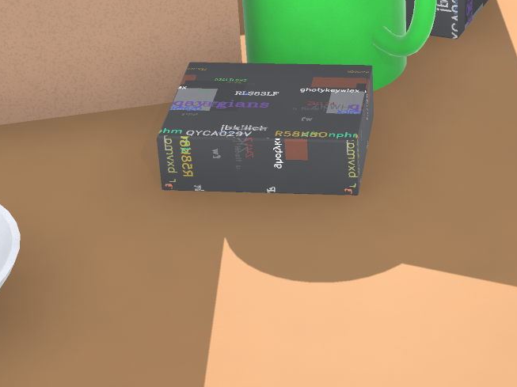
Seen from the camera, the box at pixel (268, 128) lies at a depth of 67.5 cm.
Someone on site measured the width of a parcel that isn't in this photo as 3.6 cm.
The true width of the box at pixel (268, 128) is 9.2 cm.
